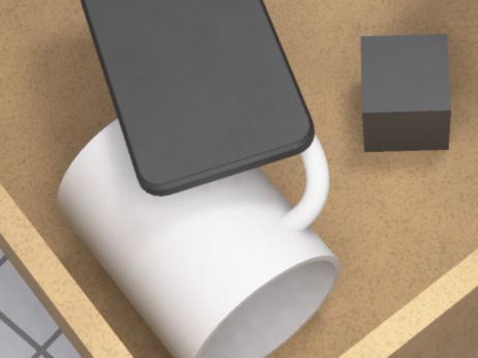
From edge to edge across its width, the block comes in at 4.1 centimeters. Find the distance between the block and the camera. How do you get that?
True size = 4.1 cm (from the question)
Edges: (362, 94), (449, 91)
Size in the image = sqrt((449 - 362)^2 + (94 - 91)^2) = 87 px
Focal length: about 1440 px
Depth = focal length * true size / size in the image = 1440 * 4.1 / 87 = 67.9 cm
